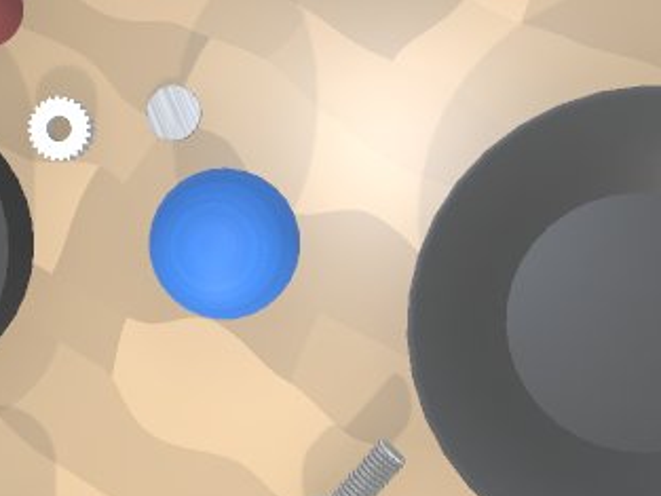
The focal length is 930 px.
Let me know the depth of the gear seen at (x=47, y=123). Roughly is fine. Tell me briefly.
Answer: Around 32cm.
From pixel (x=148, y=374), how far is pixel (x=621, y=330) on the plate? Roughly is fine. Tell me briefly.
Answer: Around 16cm, point to point.
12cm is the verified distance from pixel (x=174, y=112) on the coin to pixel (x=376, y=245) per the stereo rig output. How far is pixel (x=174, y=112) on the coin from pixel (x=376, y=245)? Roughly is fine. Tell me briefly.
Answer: According to the information above, 12cm.
